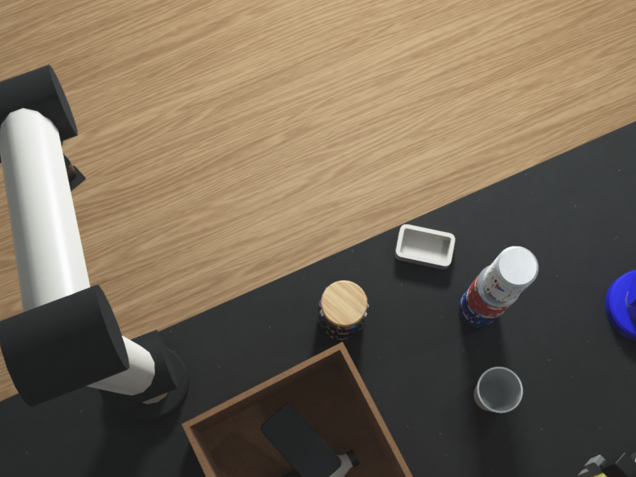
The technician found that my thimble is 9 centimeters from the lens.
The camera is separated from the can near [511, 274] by 147 centimeters.
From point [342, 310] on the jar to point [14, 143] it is 65 centimeters.
